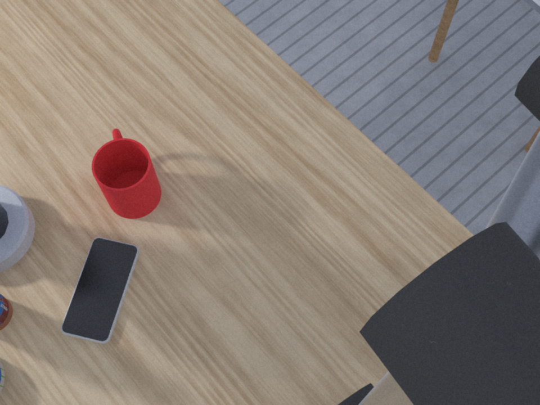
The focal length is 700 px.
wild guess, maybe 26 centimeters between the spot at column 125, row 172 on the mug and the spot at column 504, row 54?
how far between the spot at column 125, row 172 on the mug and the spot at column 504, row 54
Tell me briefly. Looks like 139.5 centimeters.
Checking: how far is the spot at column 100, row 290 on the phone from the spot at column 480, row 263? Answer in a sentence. The distance is about 70 centimeters.
